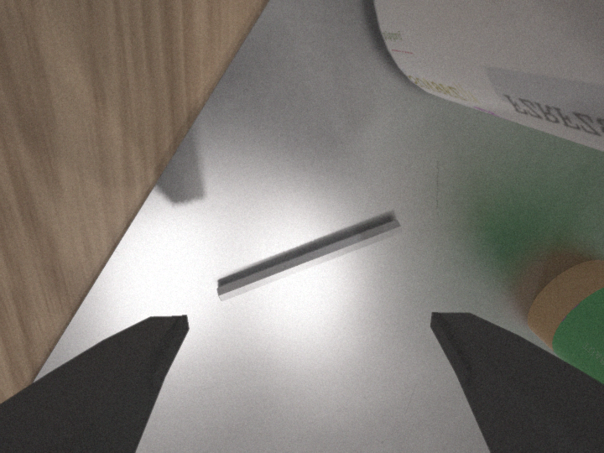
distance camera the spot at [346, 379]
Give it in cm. 16.6 cm.
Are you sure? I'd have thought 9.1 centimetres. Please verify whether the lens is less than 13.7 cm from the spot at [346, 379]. No.
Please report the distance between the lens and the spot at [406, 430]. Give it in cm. 20.3 cm.
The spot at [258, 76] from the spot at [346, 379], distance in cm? 13.7 cm.
